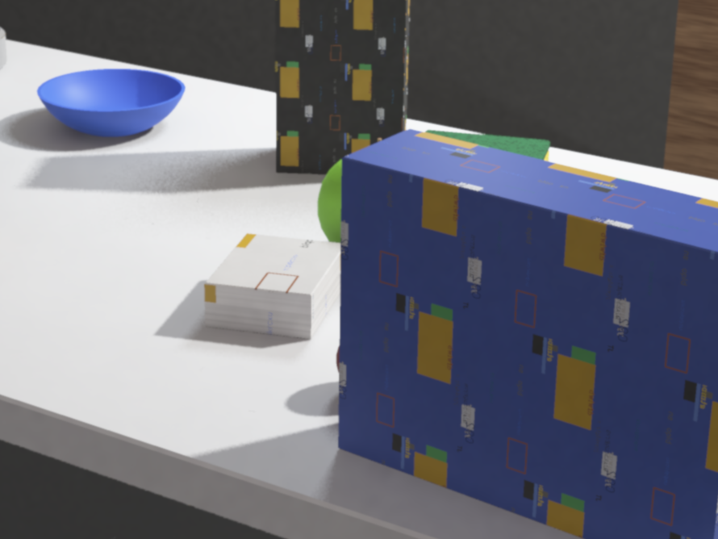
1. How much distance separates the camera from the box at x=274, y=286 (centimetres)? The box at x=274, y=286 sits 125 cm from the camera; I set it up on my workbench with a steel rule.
The depth is 125 cm.
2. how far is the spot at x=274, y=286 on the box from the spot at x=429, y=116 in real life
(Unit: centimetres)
Straight line: 322.5 cm.
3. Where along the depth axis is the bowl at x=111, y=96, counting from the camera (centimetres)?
The camera is 175 cm from the bowl at x=111, y=96.
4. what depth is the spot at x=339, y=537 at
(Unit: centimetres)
103.9 cm.
